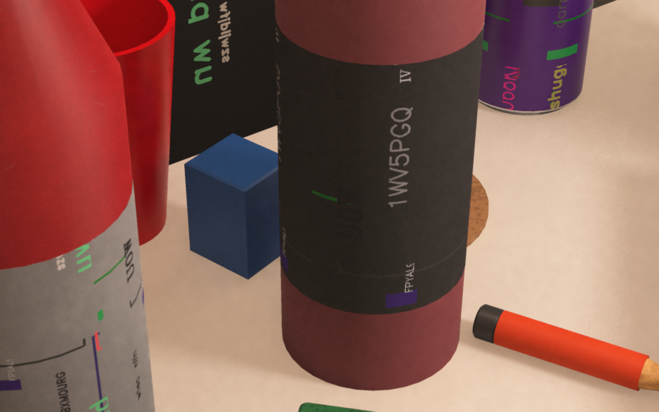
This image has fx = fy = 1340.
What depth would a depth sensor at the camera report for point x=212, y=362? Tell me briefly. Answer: Looks like 55.7 centimeters.
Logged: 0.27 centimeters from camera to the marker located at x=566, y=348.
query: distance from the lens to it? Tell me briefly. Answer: I think there's been a mix-up: it looks like 54.6 centimeters, not 0.27 centimeters.
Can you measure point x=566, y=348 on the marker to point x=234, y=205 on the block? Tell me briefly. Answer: 15.4 centimeters
